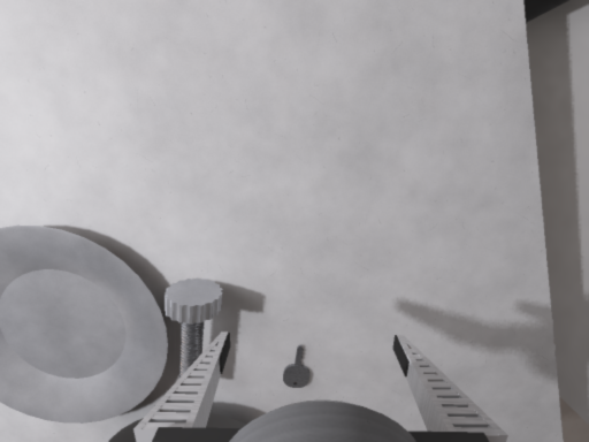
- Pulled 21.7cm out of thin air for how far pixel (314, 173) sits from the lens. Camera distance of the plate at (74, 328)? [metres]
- Approximately 0.288 meters.
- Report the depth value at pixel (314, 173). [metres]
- Approximately 0.252 meters.
